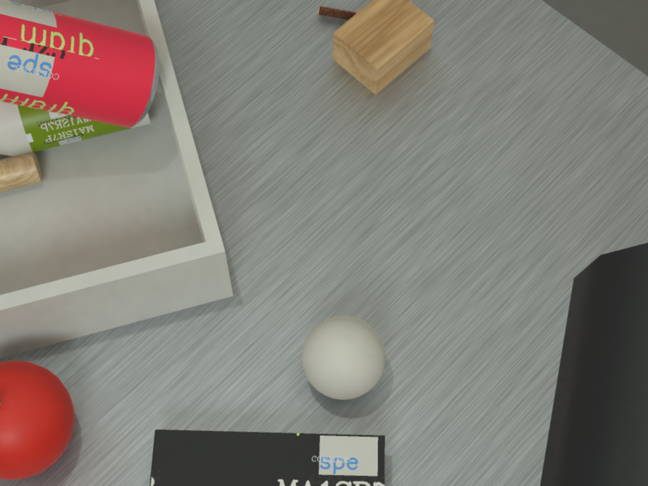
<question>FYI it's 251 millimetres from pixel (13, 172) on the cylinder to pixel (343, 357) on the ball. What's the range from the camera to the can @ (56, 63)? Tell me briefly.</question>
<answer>Depth: 655 millimetres.</answer>
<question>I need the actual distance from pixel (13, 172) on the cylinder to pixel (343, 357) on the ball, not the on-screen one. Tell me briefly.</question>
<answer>Straight line: 251 millimetres.</answer>
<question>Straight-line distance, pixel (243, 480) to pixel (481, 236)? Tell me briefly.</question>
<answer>223 millimetres</answer>
